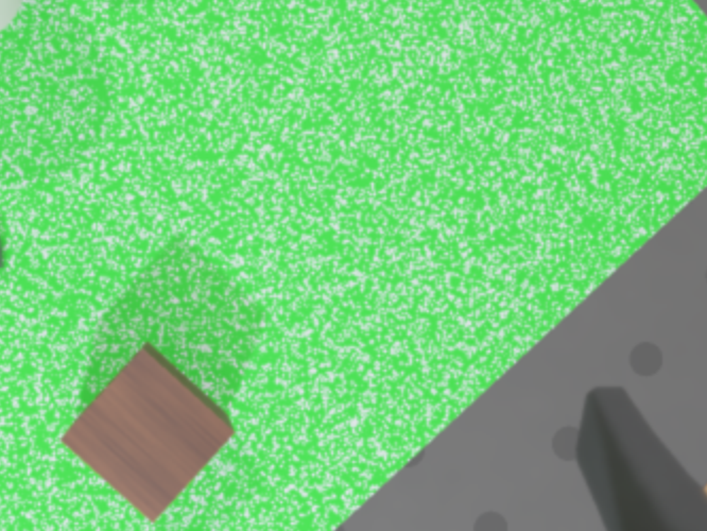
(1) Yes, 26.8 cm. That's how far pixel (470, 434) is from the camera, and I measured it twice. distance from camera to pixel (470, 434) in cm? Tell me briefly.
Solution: The camera sees pixel (470, 434) at a depth of 26.8 cm.
